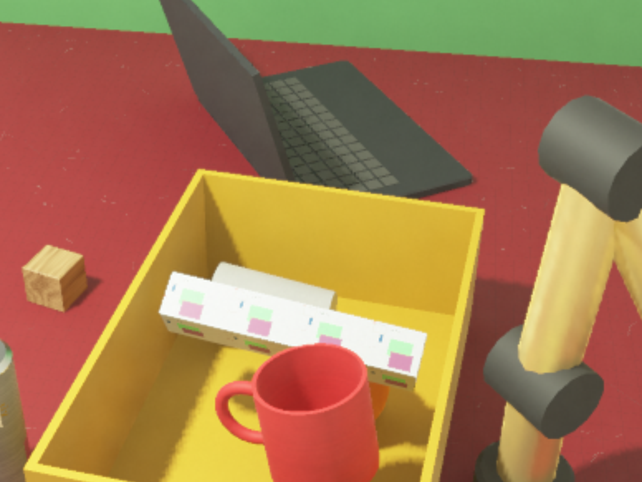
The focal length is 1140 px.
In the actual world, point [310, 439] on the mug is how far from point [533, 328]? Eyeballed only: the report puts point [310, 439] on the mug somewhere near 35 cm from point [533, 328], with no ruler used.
About 16.8 cm, straight-line.
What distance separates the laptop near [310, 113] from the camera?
The depth is 134.7 cm.
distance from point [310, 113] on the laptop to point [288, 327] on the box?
roughly 53.6 cm
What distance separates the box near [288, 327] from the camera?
It's roughly 85.6 cm from the lens.
